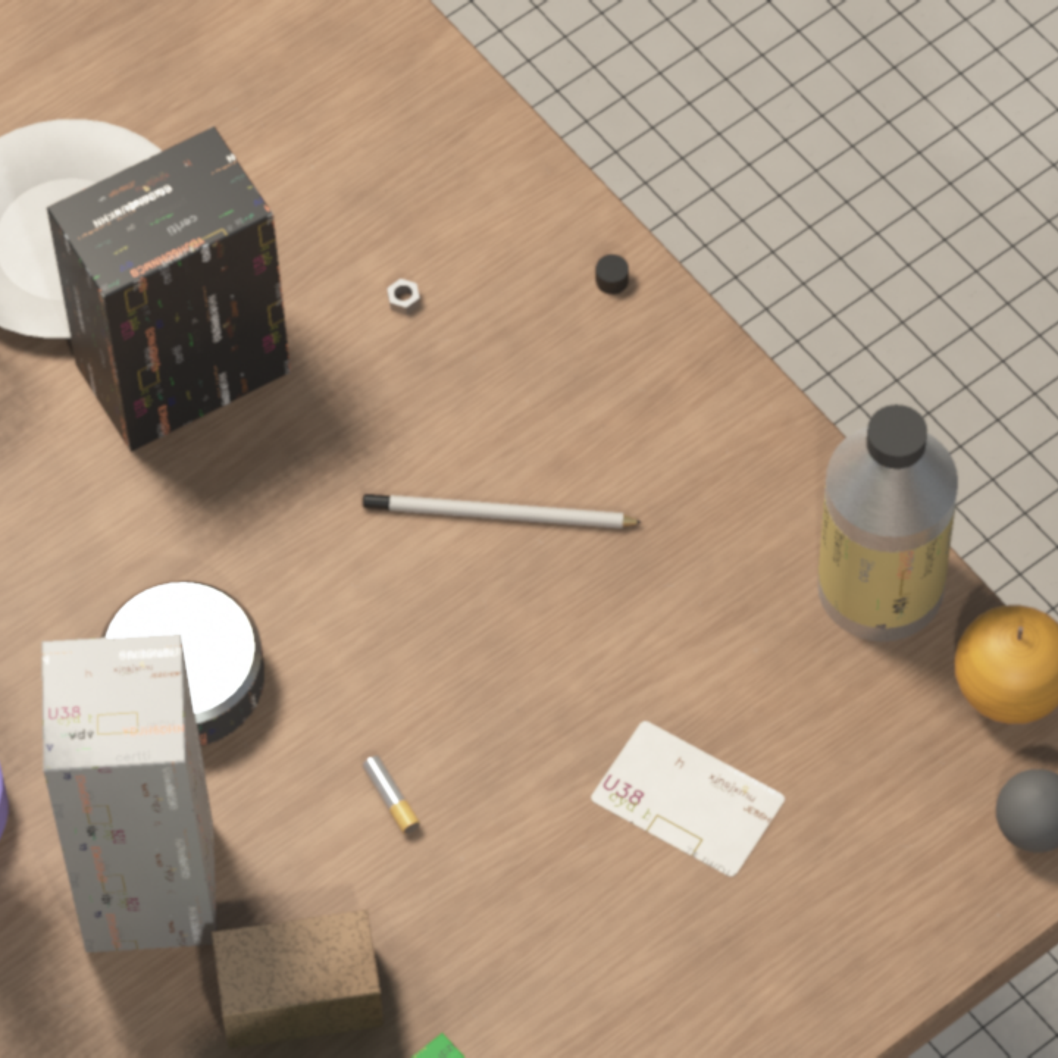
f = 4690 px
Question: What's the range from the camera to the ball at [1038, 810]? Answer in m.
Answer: 2.37 m

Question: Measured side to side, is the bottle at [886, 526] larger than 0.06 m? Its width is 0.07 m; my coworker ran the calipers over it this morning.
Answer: yes

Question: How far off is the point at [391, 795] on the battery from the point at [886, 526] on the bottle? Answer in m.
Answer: 0.31 m

